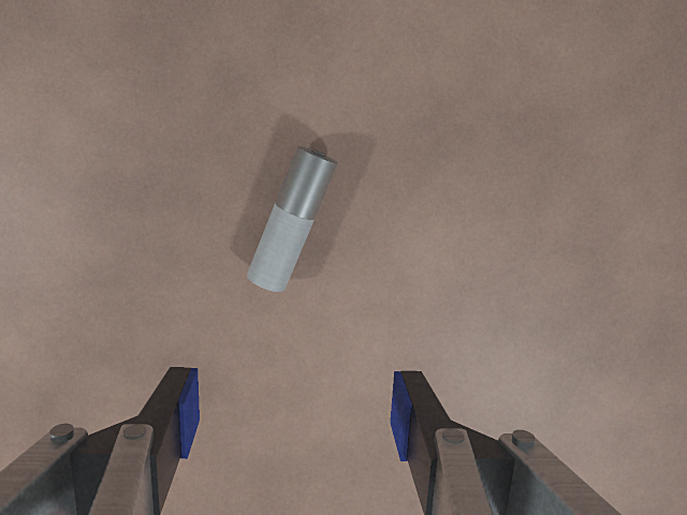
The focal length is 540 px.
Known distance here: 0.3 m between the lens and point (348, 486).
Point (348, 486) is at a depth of 0.3 m.
